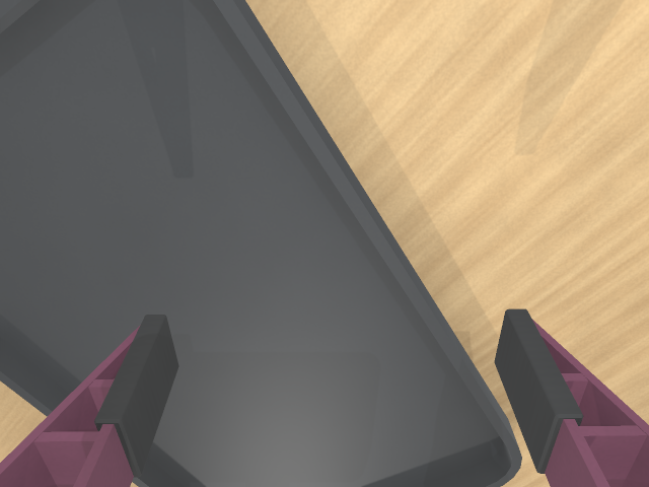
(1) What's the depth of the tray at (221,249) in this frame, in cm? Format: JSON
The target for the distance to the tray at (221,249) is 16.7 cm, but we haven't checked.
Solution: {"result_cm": 14.8}
